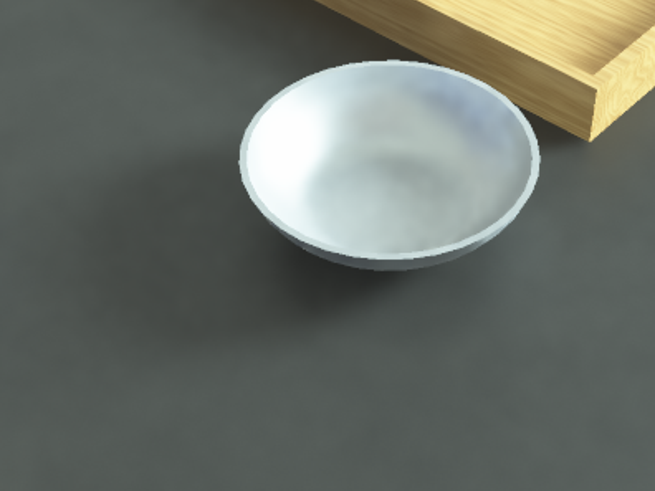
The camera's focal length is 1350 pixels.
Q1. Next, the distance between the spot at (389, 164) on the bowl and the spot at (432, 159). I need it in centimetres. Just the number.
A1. 1.8

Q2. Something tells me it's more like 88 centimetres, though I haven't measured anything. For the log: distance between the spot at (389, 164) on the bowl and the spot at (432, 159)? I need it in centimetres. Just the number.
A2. 1.8

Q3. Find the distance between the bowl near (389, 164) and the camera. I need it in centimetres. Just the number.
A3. 56.8

